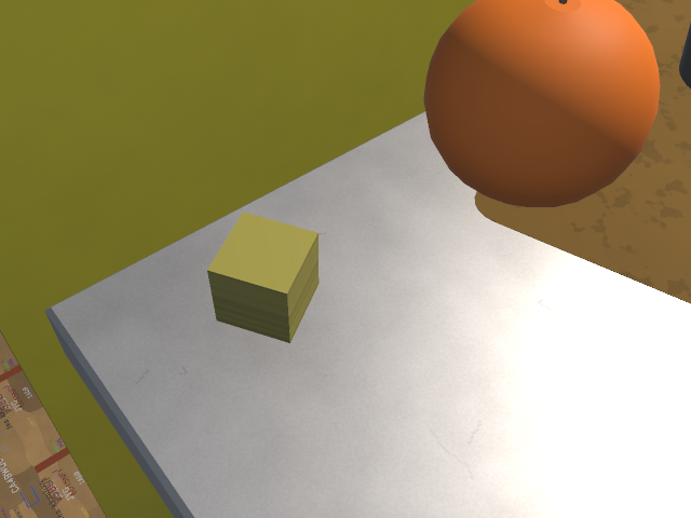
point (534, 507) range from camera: 20cm
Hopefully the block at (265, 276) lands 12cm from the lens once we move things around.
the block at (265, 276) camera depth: 22cm
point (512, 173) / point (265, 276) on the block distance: 9cm
